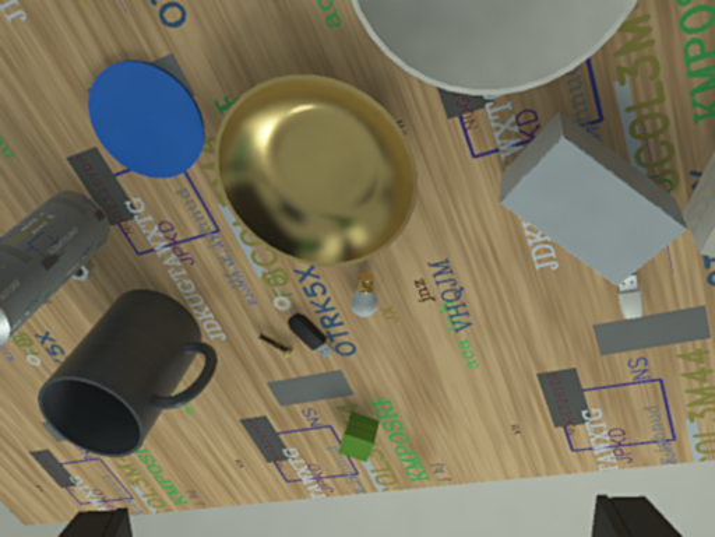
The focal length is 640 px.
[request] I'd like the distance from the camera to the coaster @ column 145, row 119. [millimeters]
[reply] About 453 mm
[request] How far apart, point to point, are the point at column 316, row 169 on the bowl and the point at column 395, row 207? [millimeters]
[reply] About 62 mm
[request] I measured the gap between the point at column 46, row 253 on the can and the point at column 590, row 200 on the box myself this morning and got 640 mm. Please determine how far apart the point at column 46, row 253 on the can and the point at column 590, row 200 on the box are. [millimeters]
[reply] 640 mm
